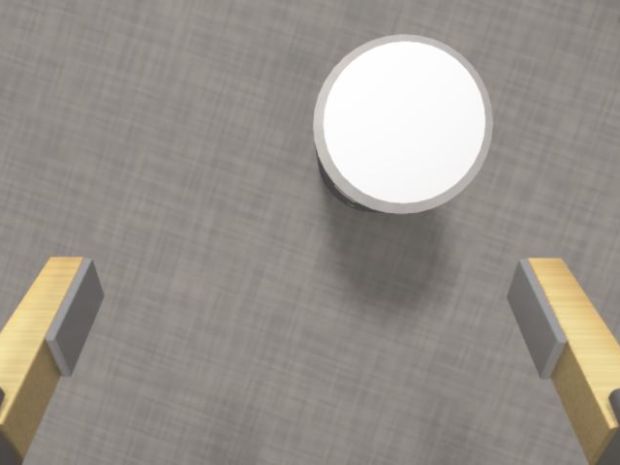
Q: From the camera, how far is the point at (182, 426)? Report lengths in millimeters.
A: roughly 328 mm
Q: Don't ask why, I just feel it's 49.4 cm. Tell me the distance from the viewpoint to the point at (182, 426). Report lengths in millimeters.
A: roughly 328 mm
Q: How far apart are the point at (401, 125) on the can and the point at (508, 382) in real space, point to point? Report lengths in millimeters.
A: roughly 198 mm
